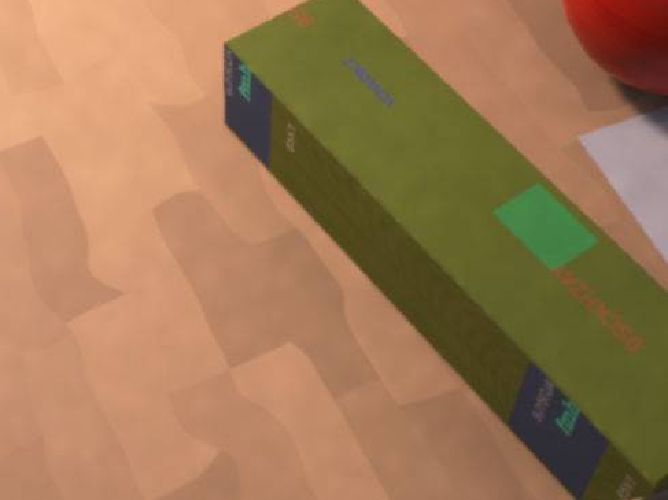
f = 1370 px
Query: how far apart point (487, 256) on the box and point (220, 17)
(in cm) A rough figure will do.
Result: 15 centimetres
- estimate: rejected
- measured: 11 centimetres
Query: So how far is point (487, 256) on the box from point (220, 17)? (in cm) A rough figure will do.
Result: 11 centimetres
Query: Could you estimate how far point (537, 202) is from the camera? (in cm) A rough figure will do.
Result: 28 centimetres
